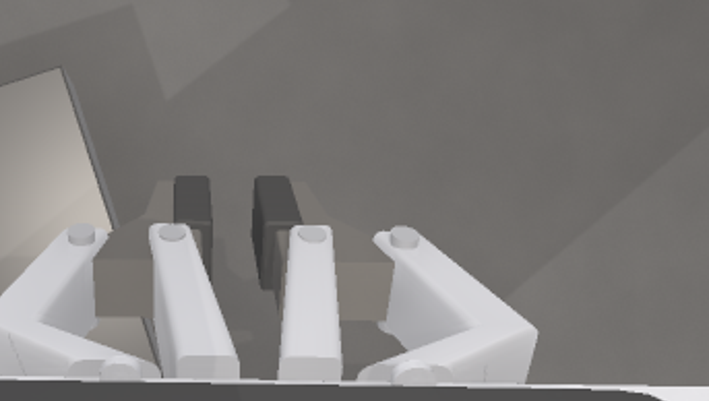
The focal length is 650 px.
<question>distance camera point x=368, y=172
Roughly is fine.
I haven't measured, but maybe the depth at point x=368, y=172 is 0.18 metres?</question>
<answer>~0.24 metres</answer>
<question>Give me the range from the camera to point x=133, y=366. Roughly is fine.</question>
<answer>~0.07 metres</answer>
